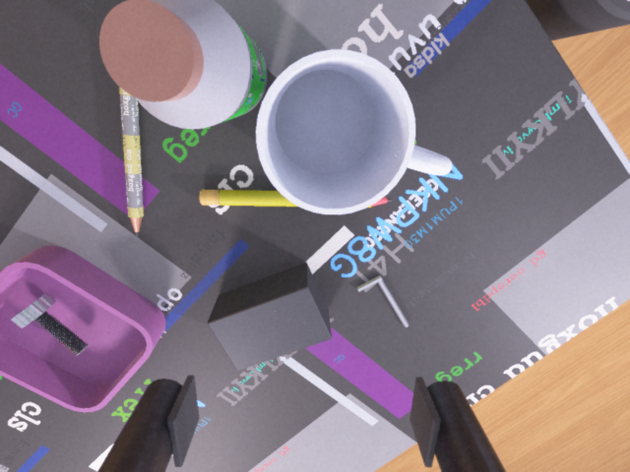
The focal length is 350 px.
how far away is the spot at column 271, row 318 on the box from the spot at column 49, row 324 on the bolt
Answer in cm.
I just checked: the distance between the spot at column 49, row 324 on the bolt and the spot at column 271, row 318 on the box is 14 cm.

14

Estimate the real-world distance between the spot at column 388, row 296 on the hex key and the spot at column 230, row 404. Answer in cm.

14.9

